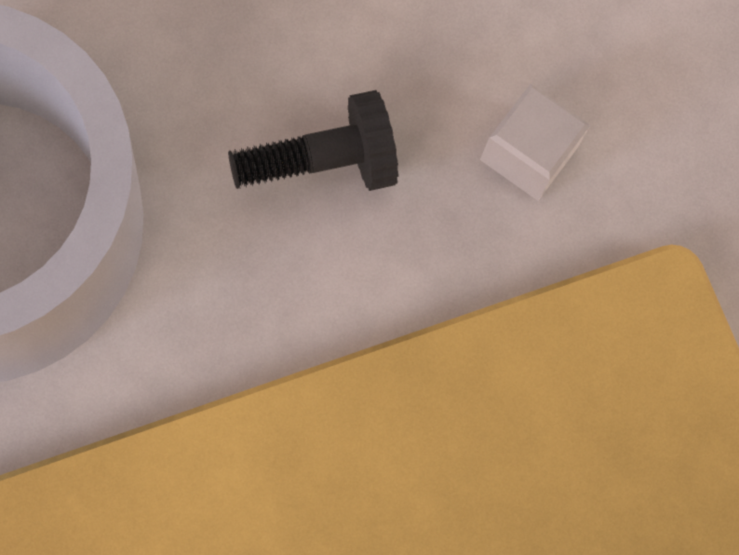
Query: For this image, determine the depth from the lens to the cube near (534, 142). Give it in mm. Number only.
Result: 457
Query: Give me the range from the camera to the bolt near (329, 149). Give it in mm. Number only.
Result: 453
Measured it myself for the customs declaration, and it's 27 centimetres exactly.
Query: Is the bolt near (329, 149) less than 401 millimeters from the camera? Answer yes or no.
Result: Yes.
